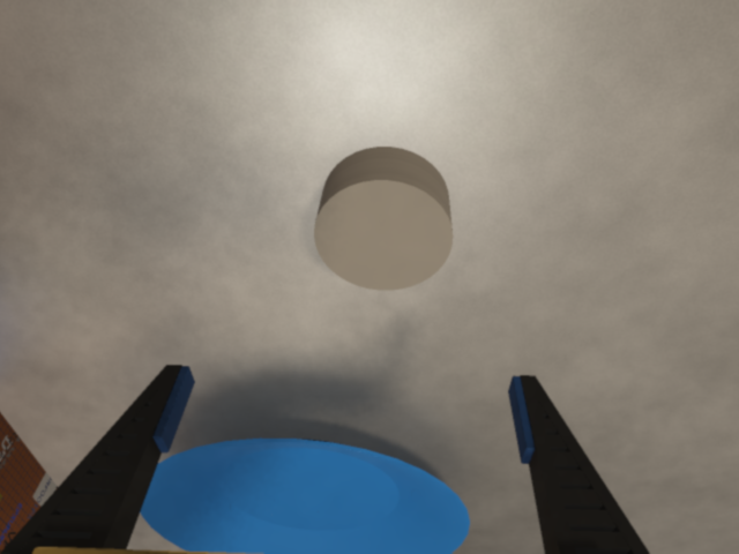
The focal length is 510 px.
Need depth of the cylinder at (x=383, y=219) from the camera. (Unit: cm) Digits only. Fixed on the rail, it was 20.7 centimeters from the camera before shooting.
20.7
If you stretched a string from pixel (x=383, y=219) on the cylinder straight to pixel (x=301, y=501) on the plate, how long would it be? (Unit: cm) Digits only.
31.4
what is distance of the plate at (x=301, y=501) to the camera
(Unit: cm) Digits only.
43.2
